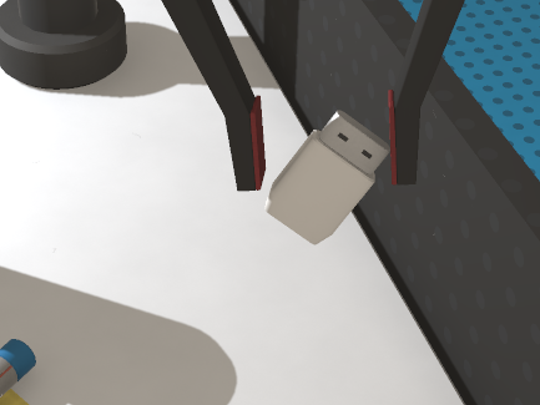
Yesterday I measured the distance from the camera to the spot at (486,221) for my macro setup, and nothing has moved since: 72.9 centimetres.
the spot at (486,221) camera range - 72.9 centimetres.
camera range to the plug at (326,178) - 46.3 centimetres.
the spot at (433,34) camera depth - 43.5 centimetres.
